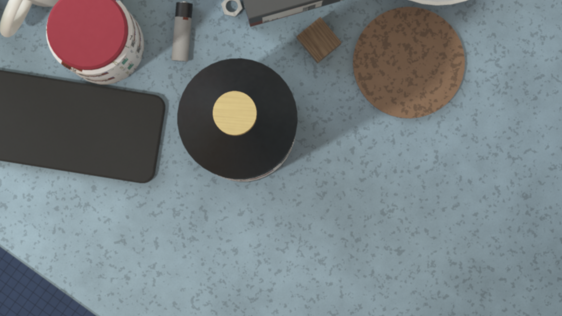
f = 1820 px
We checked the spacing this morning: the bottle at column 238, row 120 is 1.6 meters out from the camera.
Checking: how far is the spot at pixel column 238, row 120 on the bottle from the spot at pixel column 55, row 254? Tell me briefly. Straight line: 0.47 meters.
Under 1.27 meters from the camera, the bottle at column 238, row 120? Nope
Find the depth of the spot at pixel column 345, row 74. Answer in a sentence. It's 2 meters away.
